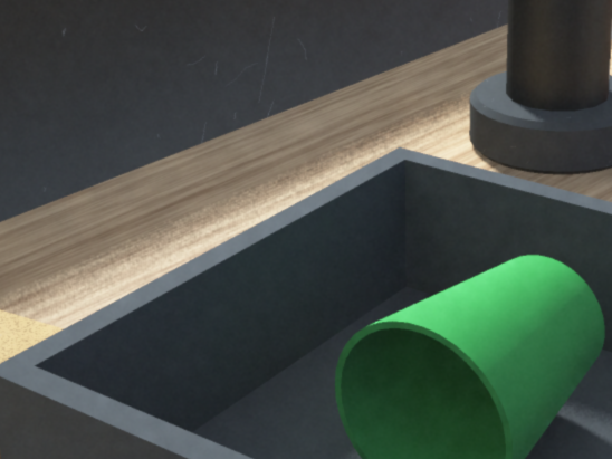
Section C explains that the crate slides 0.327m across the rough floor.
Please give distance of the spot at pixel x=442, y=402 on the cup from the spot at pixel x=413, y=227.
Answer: 0.136m.
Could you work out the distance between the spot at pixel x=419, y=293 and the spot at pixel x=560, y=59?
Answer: 0.212m.
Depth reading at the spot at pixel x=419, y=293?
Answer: 0.704m.
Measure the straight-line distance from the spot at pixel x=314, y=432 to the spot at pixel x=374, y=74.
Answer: 0.611m.
